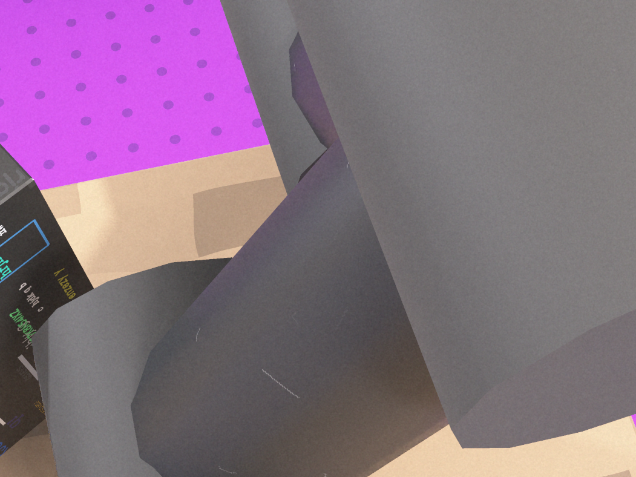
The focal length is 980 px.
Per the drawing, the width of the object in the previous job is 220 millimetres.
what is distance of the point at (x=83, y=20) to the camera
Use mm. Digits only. 1404
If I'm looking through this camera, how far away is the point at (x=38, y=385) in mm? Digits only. 427
